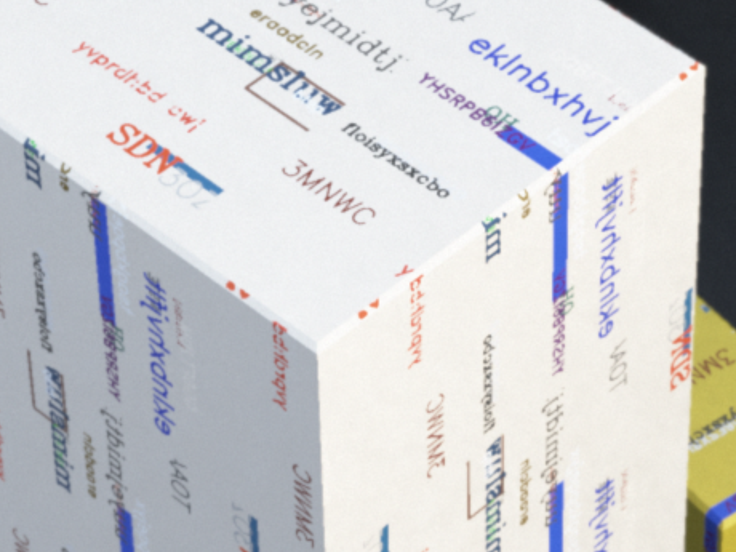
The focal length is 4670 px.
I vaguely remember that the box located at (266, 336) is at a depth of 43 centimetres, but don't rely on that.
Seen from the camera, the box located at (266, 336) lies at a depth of 54 centimetres.
